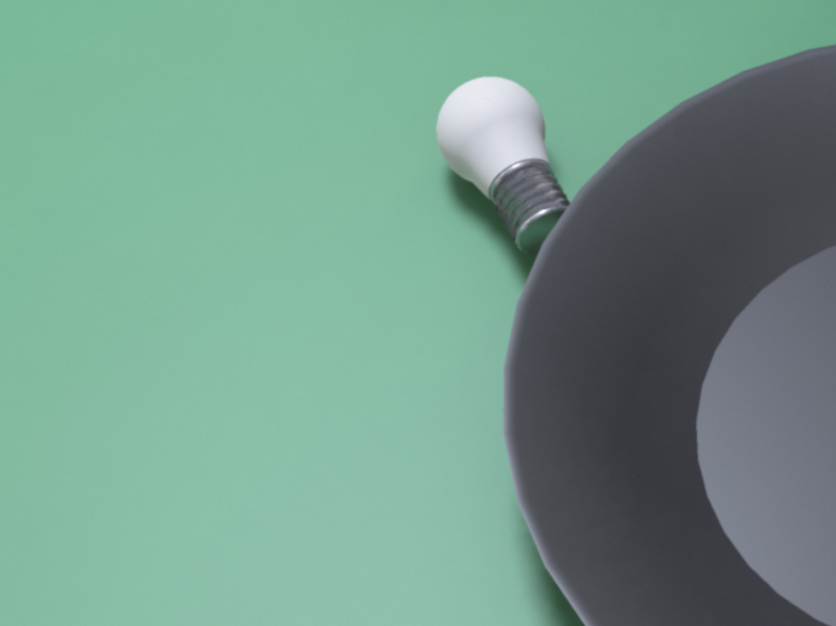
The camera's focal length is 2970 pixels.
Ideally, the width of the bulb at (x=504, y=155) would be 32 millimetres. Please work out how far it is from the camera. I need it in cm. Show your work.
True size ≈ 2.2 cm
Edge pixels: (478, 187), (544, 130)
Apparent size = sqrt((544 - 478)^2 + (187 - 130)^2) = 87 px
Depth = focal length * true size / apparent size = 2970 * 2.2 / 87 = 75.1 cm
